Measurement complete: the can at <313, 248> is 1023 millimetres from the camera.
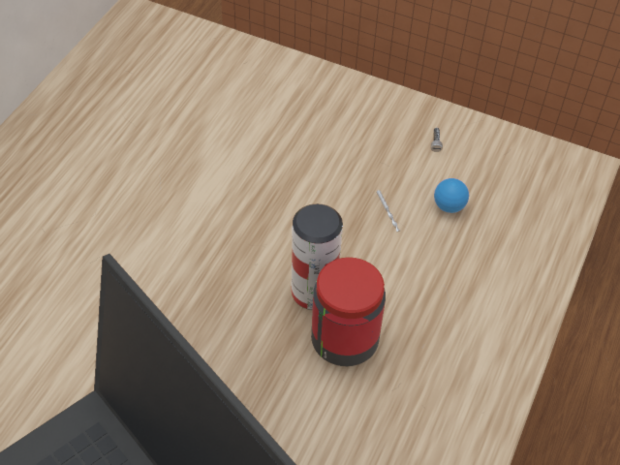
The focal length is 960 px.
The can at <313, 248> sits 1023 millimetres from the camera.
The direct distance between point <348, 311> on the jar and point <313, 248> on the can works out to 81 millimetres.
